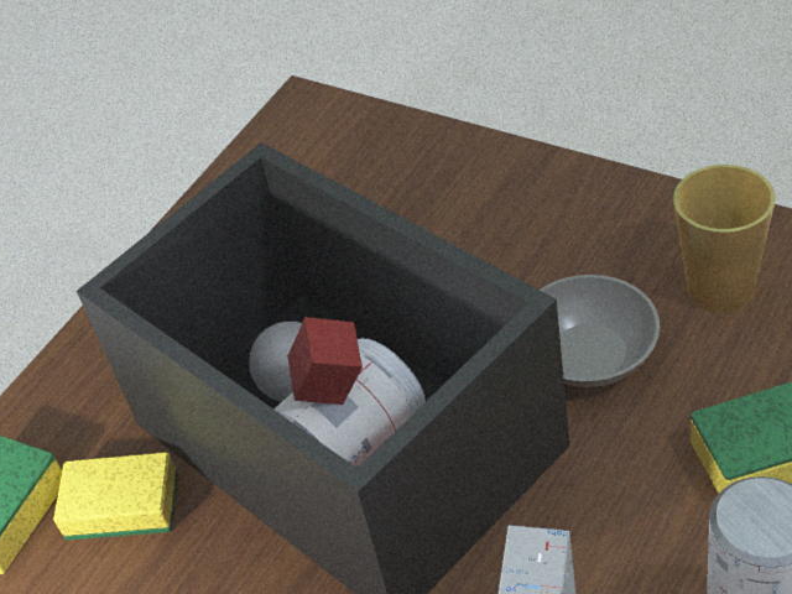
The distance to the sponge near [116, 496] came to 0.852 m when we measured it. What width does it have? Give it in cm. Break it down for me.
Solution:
Distance ≈ 85.2 cm (given)
Edges: (113, 456), (119, 535)
Apparent size = √((119 - 113)² + (535 - 456)²) = 79 px
Focal length ≈ 1380 px
Actual size = distance × apparent size / focal length = 85.2 × 79 / 1380 = 4.9 cm
